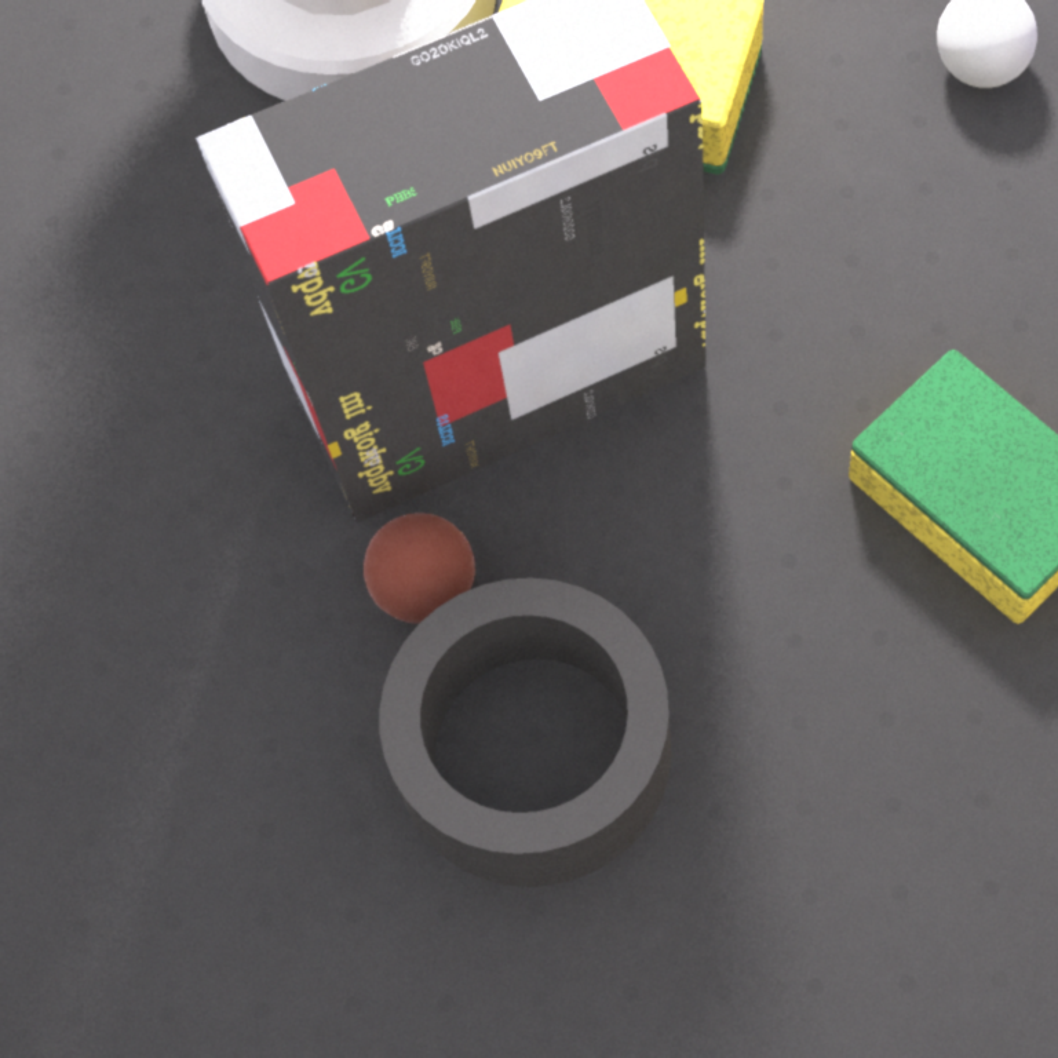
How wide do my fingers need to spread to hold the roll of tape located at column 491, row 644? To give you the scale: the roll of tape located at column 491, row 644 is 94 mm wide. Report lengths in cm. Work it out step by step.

Physical size = 9.4 cm (from the question)
So the width is 9.4 cm.
